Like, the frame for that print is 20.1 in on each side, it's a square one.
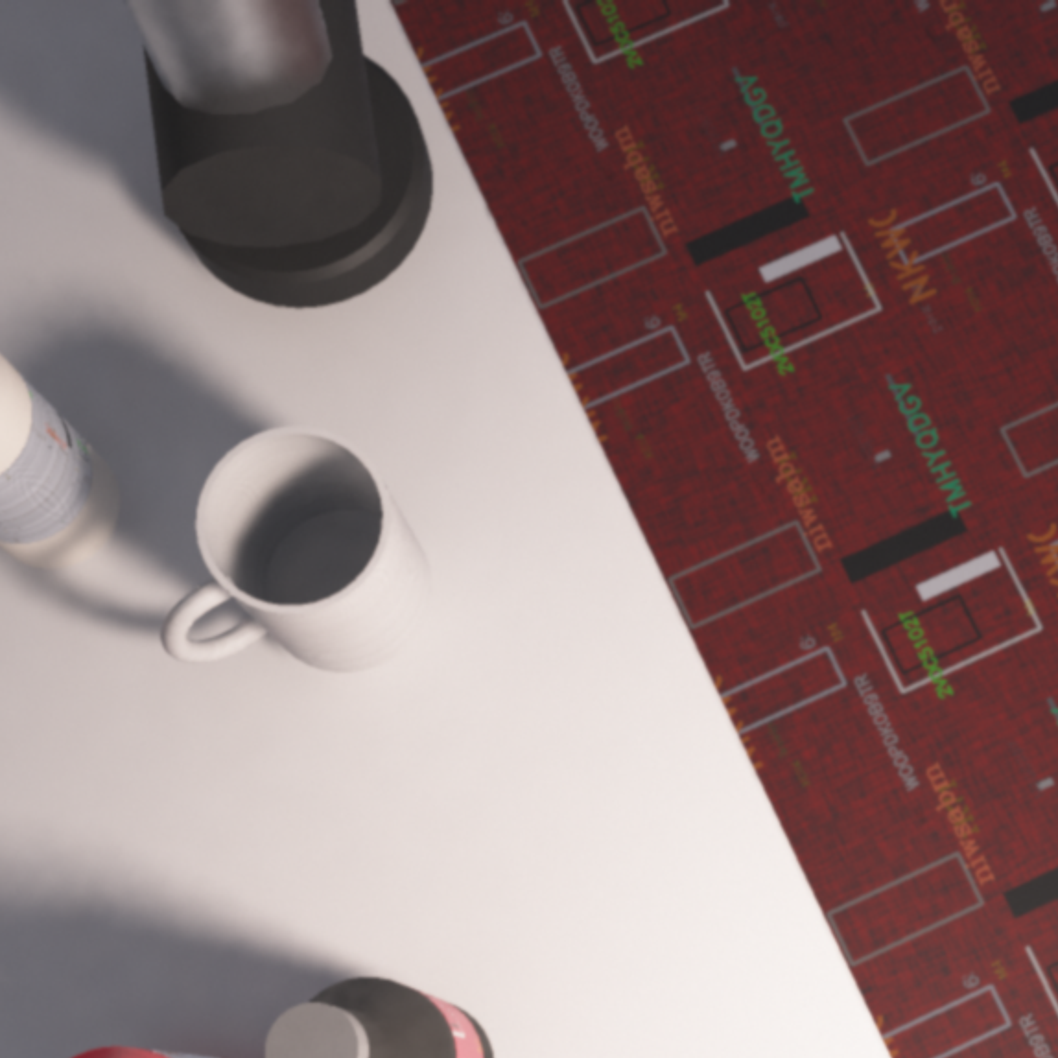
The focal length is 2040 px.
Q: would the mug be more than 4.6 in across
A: no
